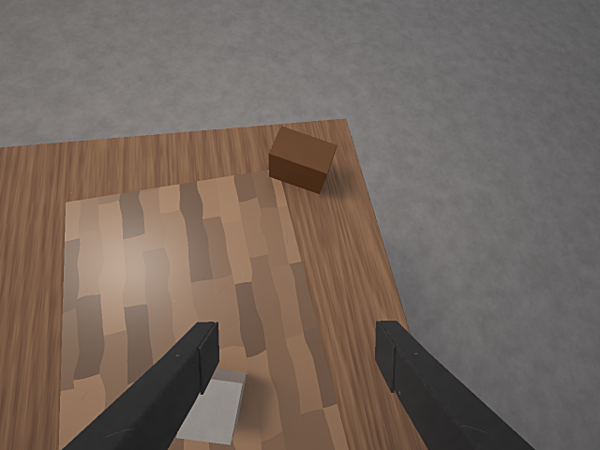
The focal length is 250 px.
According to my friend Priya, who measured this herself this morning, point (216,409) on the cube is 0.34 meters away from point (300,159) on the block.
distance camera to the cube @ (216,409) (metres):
0.29
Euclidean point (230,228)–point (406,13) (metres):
2.31
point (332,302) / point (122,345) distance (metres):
0.3
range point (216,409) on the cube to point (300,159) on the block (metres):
0.34
